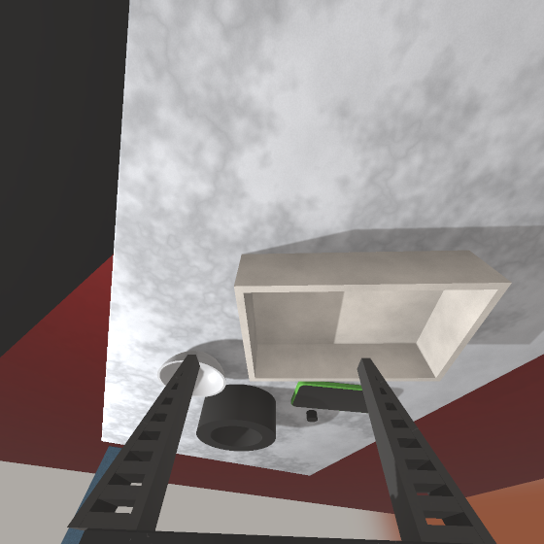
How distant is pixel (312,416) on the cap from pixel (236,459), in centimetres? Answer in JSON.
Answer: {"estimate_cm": 29.8}
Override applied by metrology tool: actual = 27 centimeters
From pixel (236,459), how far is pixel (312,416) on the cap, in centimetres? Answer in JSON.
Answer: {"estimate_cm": 27}
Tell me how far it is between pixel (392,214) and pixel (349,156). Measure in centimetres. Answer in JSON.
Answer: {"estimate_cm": 5.5}
